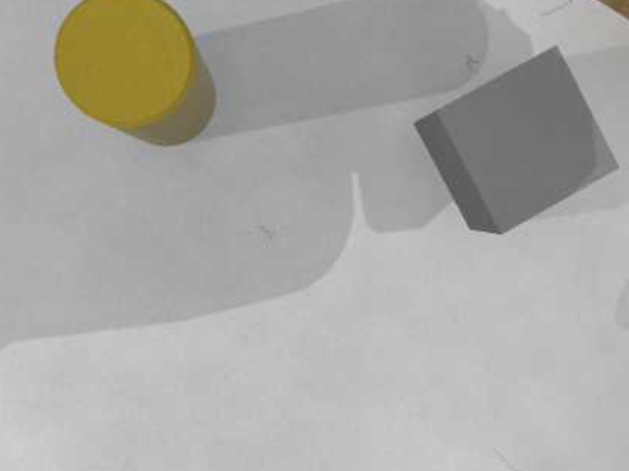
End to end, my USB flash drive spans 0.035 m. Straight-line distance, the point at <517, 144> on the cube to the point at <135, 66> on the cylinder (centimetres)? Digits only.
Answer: 6.9
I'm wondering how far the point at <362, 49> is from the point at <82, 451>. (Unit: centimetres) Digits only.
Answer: 10.1
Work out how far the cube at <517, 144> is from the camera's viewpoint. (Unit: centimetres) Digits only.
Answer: 15.5
